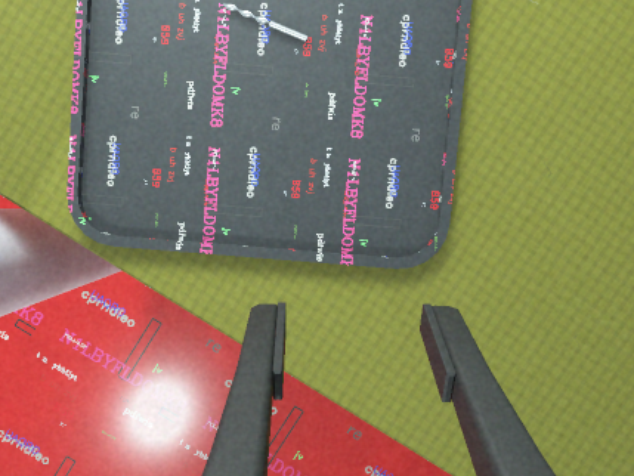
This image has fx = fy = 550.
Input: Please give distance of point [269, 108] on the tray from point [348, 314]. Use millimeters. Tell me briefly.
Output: ~155 mm
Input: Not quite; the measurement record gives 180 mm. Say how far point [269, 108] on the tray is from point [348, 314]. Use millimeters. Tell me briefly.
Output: 180 mm
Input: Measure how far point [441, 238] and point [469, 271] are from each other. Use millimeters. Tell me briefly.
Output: 40 mm
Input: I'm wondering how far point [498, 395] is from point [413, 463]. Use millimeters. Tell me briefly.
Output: I get 1424 mm.
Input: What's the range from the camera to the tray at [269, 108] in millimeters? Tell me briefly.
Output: Depth: 443 mm.
